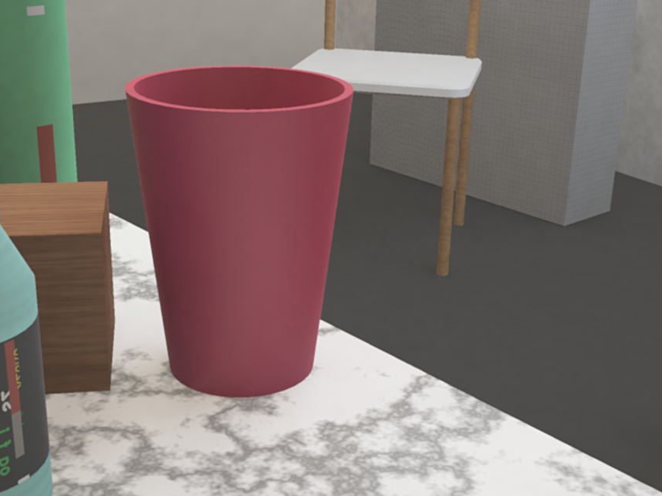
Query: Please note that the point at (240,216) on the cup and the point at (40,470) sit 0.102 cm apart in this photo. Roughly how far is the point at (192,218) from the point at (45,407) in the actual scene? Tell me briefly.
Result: approx 0.079 m
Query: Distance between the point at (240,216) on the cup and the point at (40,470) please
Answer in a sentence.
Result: I think there's been a mix-up: it looks like 0.102 m, not 0.102 cm.
